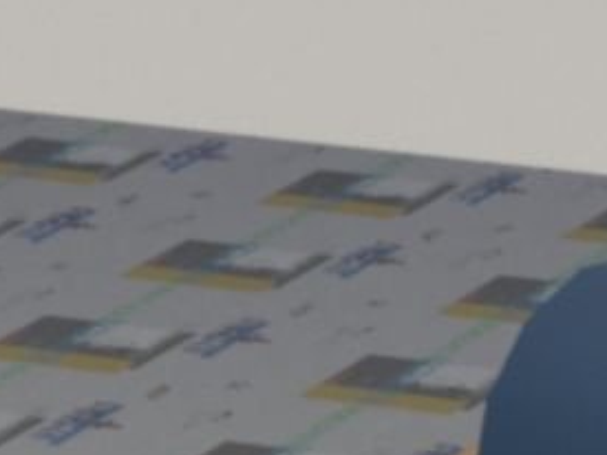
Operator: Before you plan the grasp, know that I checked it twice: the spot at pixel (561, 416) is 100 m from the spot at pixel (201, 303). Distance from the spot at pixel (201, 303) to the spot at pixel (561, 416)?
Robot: 100 m can't be right. It looks like about 4.51 m.
